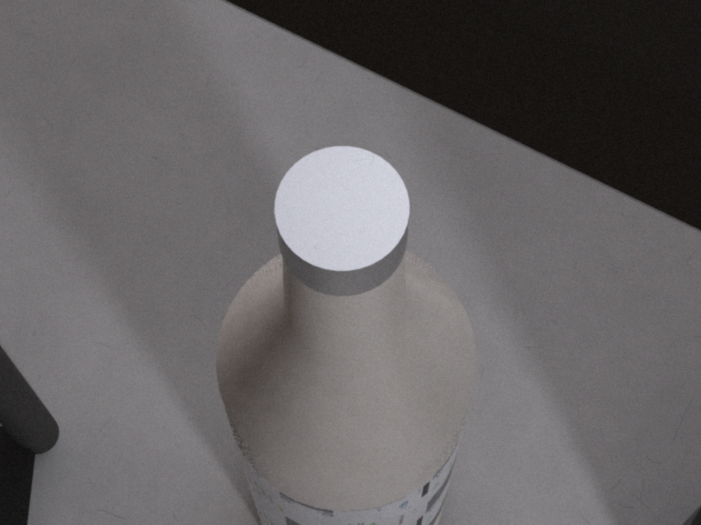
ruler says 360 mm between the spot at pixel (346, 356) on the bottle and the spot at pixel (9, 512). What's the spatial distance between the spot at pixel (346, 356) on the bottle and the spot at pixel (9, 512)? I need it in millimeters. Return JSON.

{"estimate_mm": 360}

